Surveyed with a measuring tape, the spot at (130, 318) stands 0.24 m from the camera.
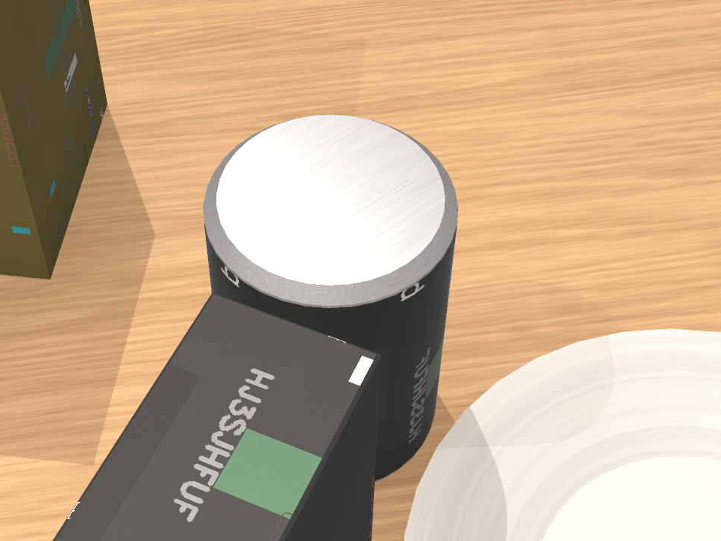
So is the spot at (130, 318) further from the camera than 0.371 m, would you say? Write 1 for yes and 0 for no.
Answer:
0
